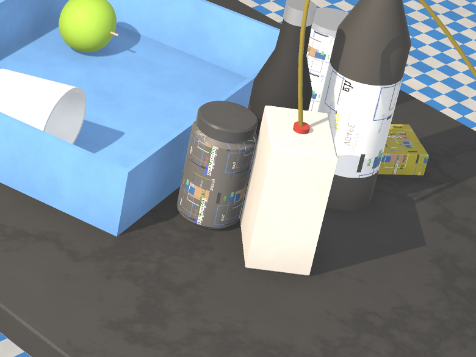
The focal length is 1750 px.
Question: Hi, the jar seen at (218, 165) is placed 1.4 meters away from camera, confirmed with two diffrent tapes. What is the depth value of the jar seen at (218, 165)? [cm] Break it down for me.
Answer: Depth ≈ 140.0 cm, as given
Answer: 140.0 cm
